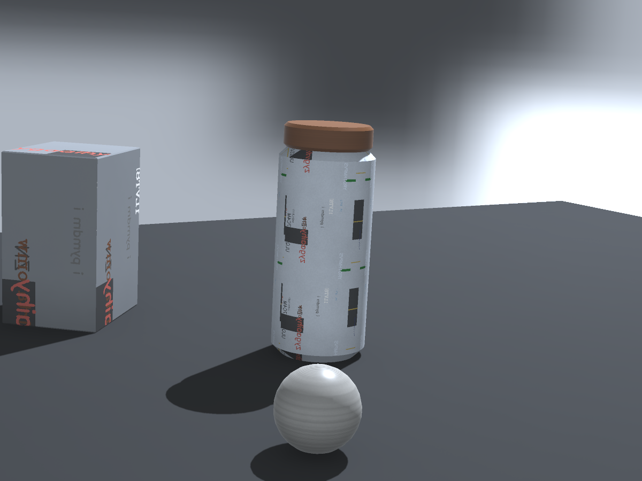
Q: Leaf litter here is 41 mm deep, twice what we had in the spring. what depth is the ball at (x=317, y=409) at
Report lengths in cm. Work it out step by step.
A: Physical size ≈ 4.2 cm
Opposite edges: (273, 408), (361, 408)
Size in the image = 361 - 273 = 88 px
Focal length ≈ 1030 px
Depth = focal length * physical size / size in the image = 1030 * 4.2 / 88 = 49.2 cm
